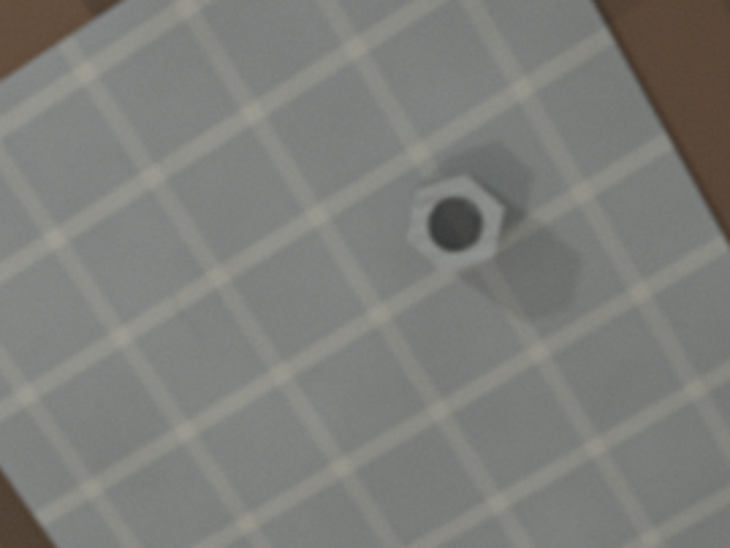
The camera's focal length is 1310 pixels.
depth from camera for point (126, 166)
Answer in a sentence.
Point (126, 166) has a depth from the camera of 40 cm.

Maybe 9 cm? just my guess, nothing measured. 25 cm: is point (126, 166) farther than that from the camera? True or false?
true

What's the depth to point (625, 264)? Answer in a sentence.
Point (625, 264) has a depth from the camera of 40 cm.

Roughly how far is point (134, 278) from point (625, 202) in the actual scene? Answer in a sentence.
From point (134, 278) to point (625, 202) it is 15 cm.

